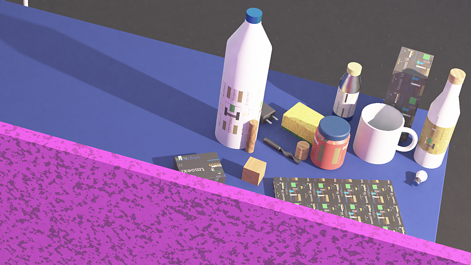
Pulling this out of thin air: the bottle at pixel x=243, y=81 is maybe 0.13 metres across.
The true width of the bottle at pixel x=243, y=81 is 0.09 metres.
